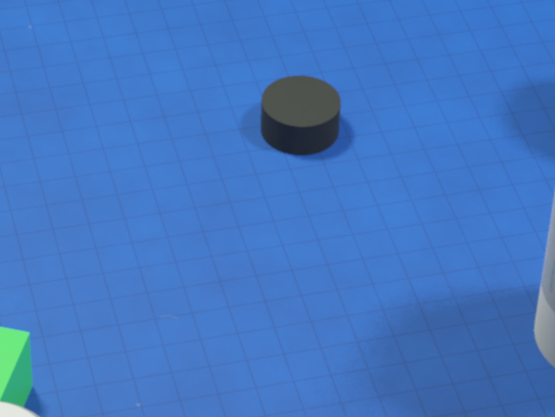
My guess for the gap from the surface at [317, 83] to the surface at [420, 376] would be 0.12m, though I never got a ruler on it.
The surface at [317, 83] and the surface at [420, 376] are 0.25m apart.
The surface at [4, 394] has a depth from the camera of 1.28m.
